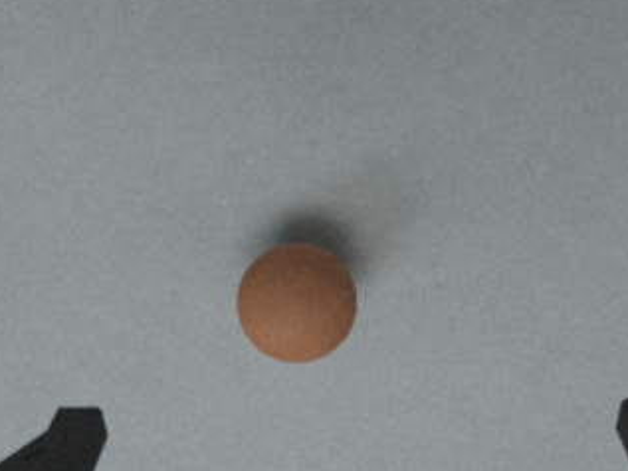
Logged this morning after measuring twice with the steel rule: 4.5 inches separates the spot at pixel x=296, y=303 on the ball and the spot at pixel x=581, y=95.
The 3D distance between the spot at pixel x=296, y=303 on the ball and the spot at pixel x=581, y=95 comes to 4.5 inches.
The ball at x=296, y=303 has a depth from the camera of 9.4 inches.
